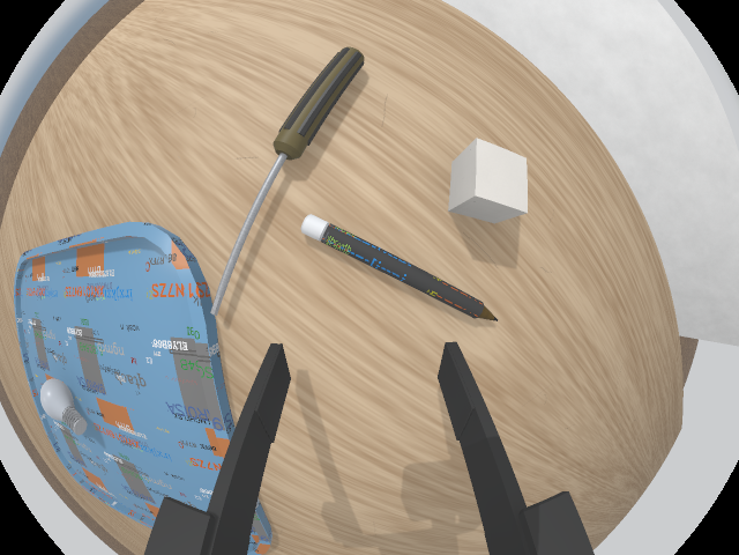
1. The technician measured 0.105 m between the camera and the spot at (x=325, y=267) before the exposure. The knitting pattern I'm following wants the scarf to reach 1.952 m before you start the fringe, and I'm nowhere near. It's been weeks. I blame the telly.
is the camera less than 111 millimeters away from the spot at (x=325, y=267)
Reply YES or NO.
YES.
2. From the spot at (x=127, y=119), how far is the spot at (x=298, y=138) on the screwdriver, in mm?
About 136 millimeters.
